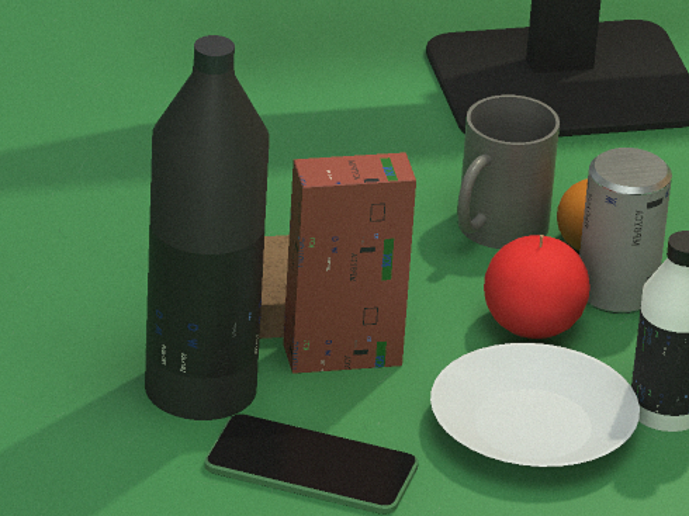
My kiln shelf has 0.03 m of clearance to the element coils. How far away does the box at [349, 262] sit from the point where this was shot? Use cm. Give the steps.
Physical size ≈ 9.5 cm
Opposite edges: (289, 260), (409, 266)
Size in pixels = √((409 - 289)² + (266 - 260)²) = 120 px
Focal length ≈ 4080 px
Depth = focal length · physical size / size in pixels = 4080 · 9.5 / 120 = 323.0 cm
